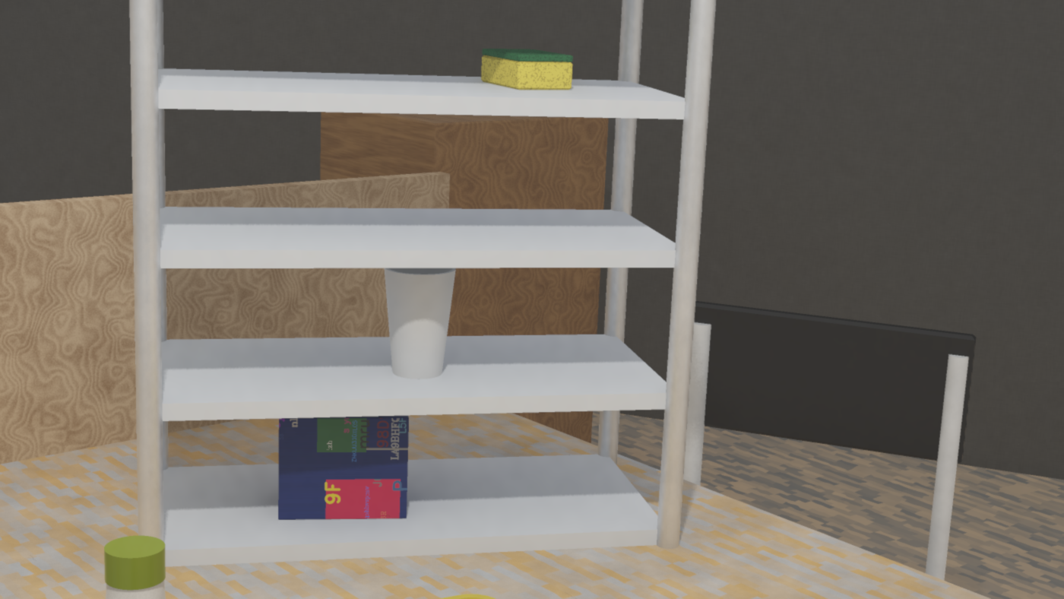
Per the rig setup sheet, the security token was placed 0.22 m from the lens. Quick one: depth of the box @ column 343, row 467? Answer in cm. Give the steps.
Real size ≈ 11.8 cm
Endpoints: (278, 468), (407, 466)
Size in the image = √((407 − 278)² + (468 − 466)²) = 129 px
Focal length ≈ 1490 px
Distance from the camera = focal length × real size / size in the image = 1490 × 11.8 / 129 = 136.3 cm
